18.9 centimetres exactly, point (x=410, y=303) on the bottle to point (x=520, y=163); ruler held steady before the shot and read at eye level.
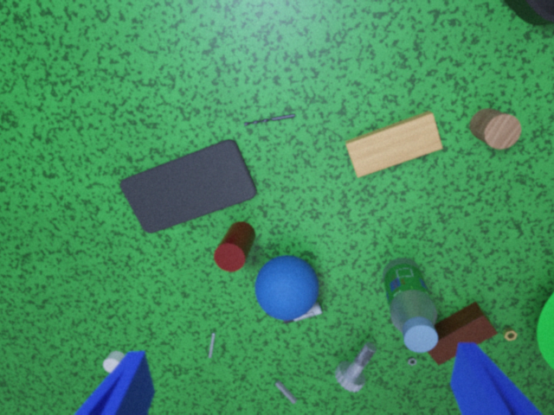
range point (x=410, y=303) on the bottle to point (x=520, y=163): 18.9 centimetres.
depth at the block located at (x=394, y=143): 40.6 centimetres.
